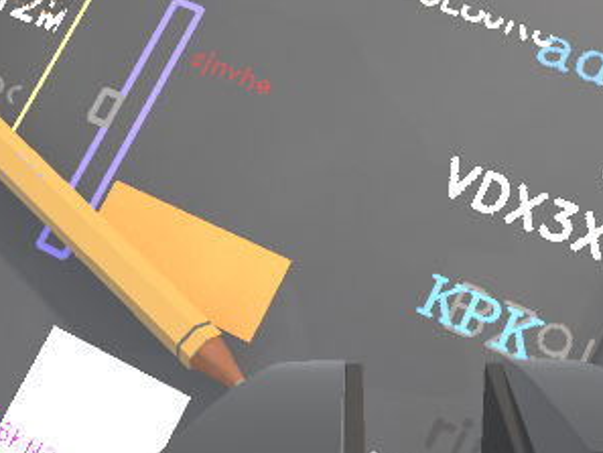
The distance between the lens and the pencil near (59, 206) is 0.17 m.
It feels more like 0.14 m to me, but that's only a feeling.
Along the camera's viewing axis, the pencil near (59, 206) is 0.17 m out.
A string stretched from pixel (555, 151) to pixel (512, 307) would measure 0.03 m.
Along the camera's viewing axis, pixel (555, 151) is 0.16 m out.
